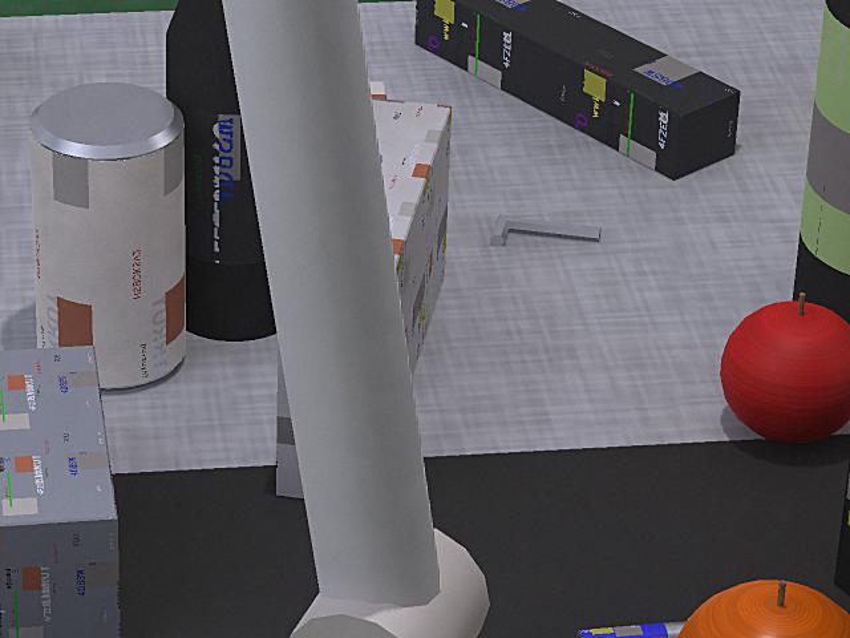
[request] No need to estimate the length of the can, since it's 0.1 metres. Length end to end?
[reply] 0.1 metres
